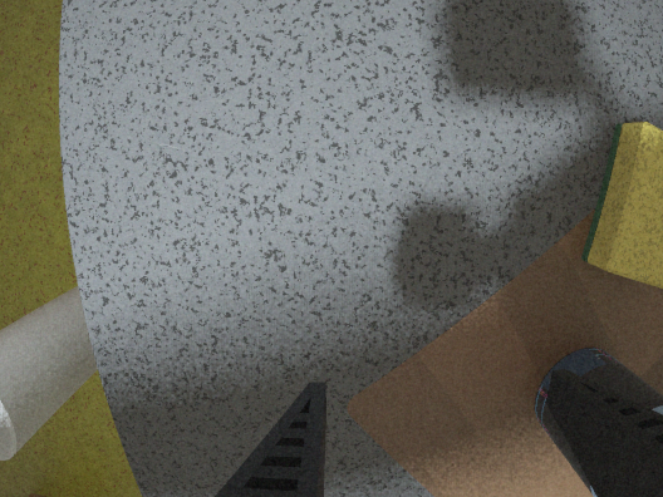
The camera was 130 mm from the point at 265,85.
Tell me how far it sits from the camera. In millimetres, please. 130
